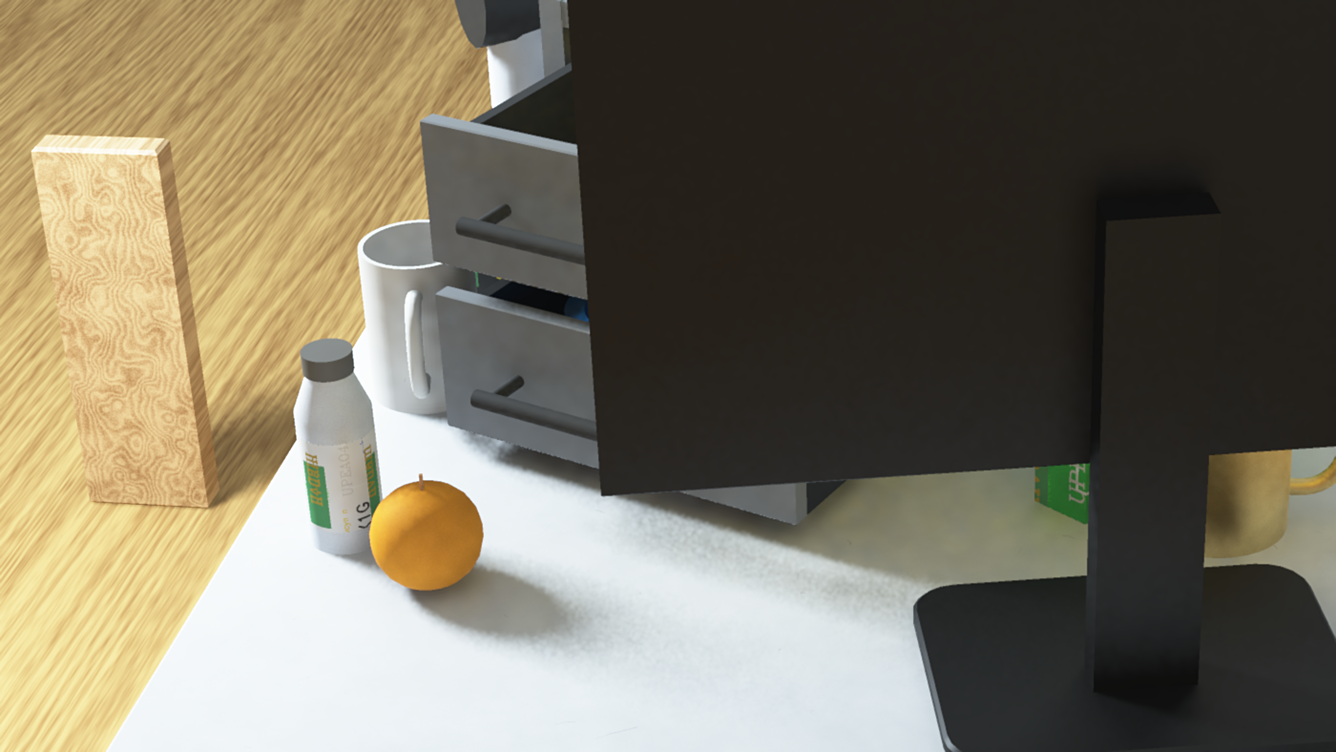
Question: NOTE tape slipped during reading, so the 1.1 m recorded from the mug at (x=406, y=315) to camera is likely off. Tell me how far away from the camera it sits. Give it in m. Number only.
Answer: 1.72

